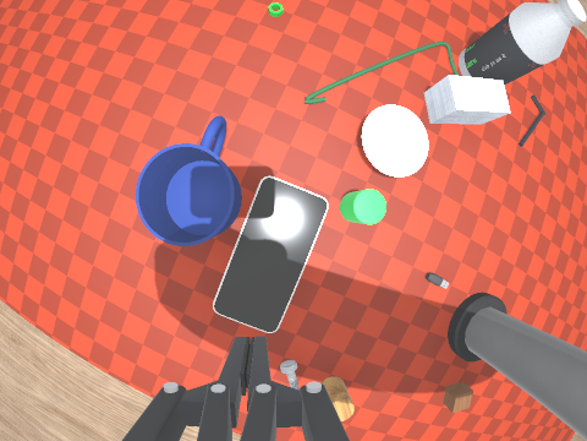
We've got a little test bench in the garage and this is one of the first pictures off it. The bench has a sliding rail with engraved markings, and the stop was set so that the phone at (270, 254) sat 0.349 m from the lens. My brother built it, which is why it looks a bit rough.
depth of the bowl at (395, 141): 0.362 m
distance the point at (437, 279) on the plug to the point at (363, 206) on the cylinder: 0.15 m
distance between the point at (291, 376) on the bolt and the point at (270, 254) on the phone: 0.149 m
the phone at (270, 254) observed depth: 0.349 m
